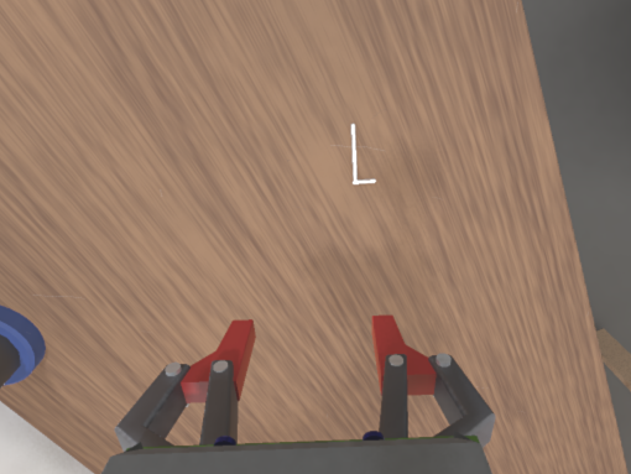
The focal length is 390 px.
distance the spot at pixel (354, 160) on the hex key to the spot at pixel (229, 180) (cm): 10.8
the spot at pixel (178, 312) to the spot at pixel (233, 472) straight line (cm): 33.9
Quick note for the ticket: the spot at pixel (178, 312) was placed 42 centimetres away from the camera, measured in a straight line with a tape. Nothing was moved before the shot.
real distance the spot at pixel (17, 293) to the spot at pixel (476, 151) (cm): 47.1
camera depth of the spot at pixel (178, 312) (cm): 42
